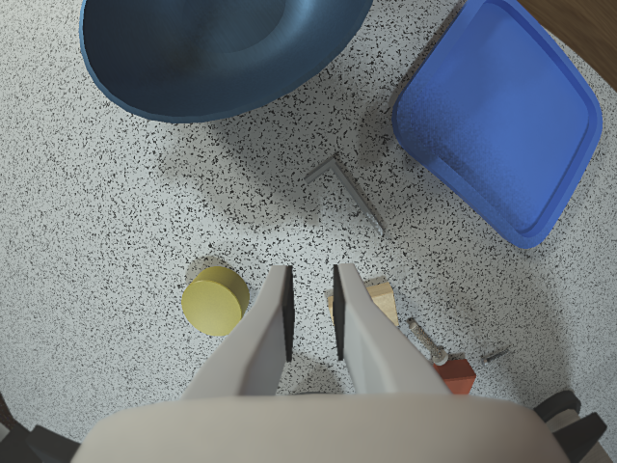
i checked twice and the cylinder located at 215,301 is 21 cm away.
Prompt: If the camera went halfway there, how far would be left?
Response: 10.5 cm

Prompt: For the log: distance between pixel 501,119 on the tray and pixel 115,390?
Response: 49.4 cm

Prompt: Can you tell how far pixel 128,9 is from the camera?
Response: 15.3 cm

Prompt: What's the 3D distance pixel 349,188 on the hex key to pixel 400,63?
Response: 10.1 cm

